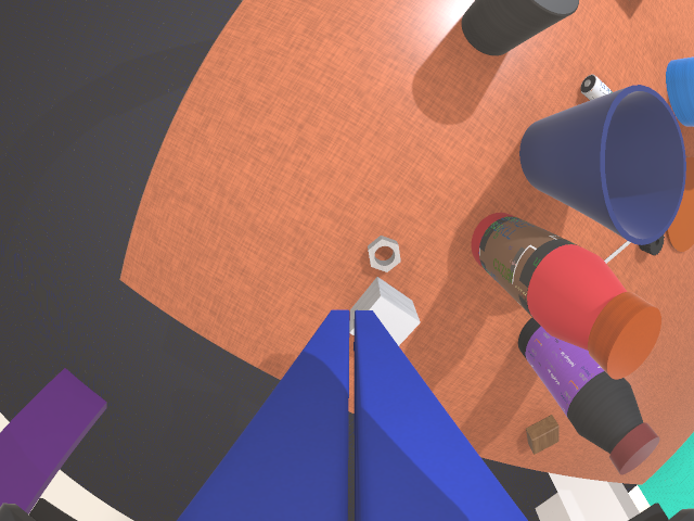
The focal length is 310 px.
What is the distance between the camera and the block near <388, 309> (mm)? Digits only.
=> 182
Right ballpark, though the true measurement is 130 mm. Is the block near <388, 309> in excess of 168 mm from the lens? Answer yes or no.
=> No.
